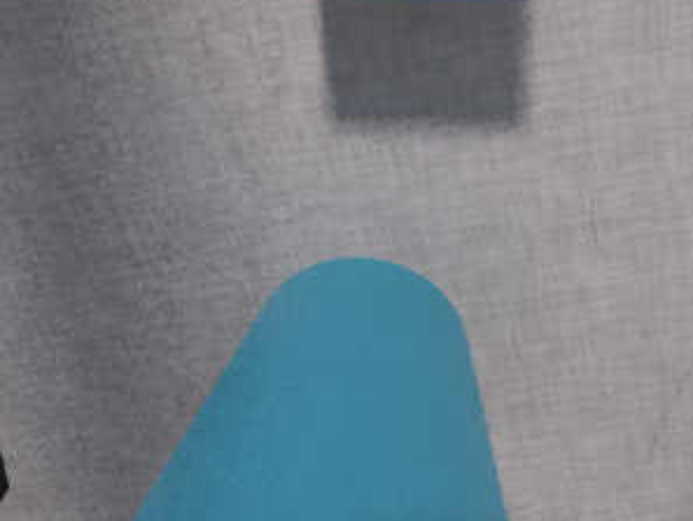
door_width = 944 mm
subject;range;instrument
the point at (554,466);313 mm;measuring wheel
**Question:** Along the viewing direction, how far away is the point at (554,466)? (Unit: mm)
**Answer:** 313 mm.

